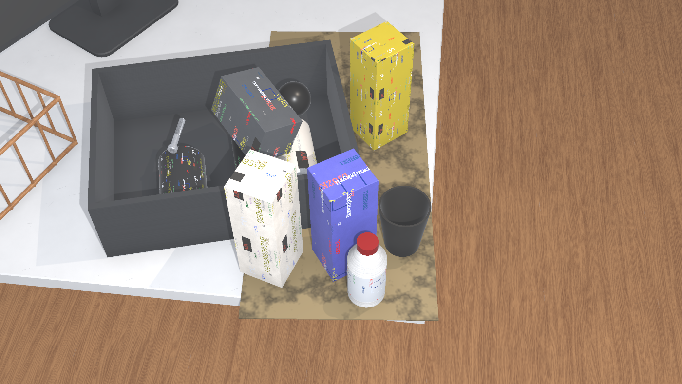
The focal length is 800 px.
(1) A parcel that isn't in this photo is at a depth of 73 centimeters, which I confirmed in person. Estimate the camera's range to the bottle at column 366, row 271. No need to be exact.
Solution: 110 centimeters.
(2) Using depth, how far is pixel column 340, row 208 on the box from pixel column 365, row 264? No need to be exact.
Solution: It's about 9 centimeters.
